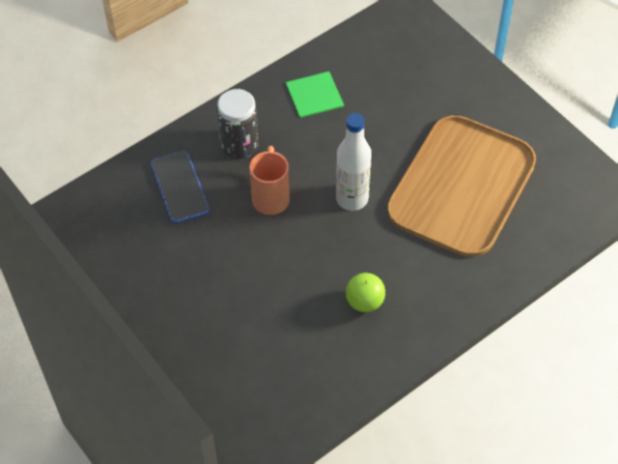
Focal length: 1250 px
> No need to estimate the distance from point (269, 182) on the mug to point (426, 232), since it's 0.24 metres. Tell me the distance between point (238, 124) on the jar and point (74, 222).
approximately 0.28 metres
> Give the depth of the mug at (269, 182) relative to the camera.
approximately 1.76 metres
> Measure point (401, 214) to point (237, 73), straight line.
approximately 1.13 metres
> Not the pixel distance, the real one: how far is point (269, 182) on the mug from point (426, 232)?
0.24 metres
